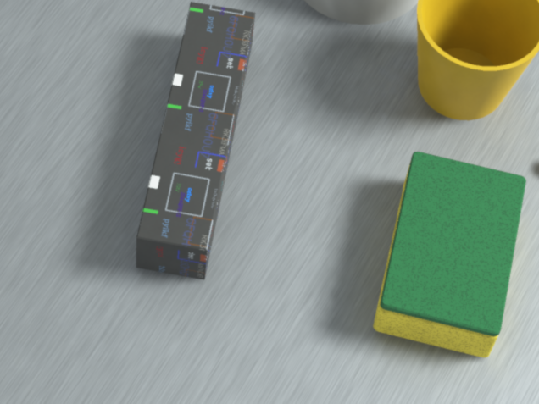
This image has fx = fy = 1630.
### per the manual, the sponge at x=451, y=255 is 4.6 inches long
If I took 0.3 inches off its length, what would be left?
4.3 inches

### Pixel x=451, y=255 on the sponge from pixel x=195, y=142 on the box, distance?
approx. 6.8 inches

